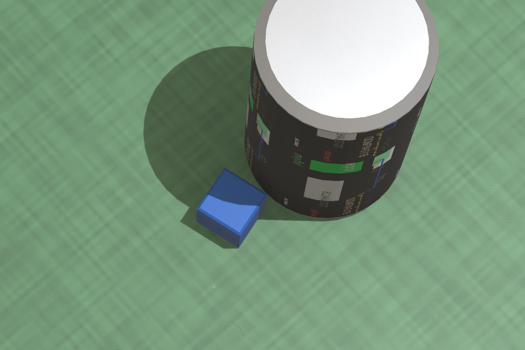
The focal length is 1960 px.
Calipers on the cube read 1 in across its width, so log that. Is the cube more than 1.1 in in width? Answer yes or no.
No
